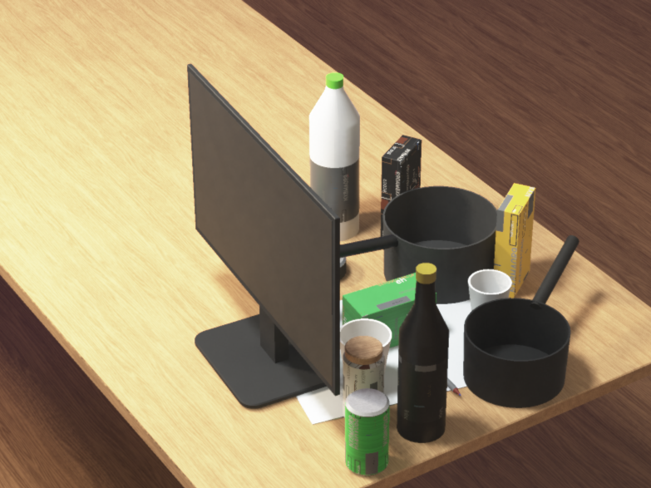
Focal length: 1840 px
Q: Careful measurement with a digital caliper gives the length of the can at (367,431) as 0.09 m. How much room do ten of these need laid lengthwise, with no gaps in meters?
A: 0.9 m
